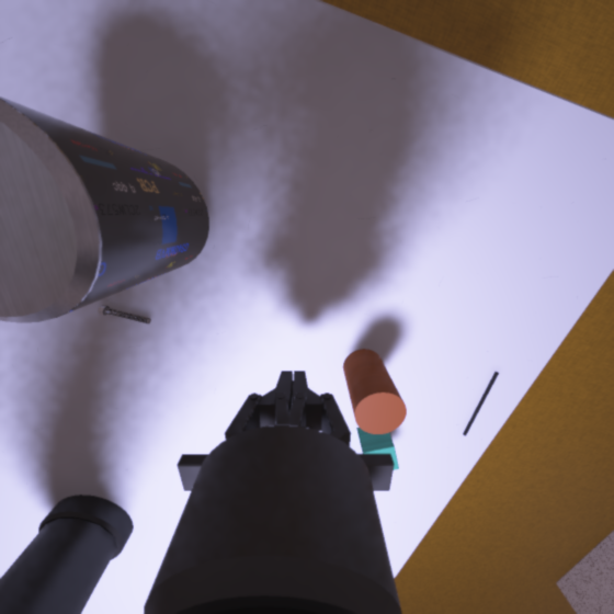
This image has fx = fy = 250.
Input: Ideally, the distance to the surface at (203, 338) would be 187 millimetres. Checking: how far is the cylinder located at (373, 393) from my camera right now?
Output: 165 millimetres
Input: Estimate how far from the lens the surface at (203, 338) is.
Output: 215 millimetres
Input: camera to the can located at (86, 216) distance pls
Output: 80 millimetres
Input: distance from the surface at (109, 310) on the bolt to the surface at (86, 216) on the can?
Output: 151 millimetres
